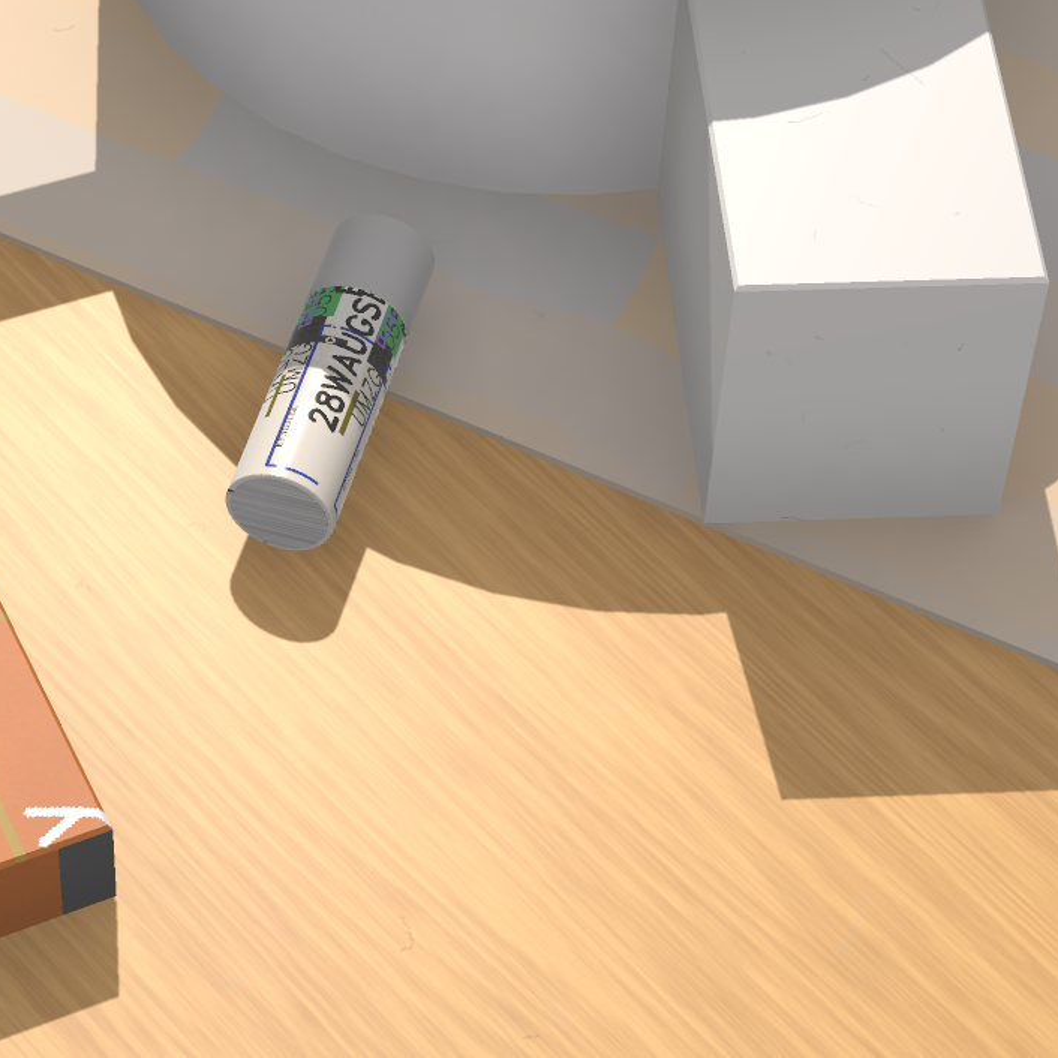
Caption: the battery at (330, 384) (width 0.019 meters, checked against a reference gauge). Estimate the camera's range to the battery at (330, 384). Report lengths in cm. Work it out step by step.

True span ≈ 1.9 cm (given)
Edges: (282, 361), (381, 402)
Span in the image = √((381 - 282)² + (402 - 361)²) = 107 px
Focal length ≈ 3890 px
Distance = focal length · true span / span in the image = 3890 · 1.9 / 107 = 69.1 cm
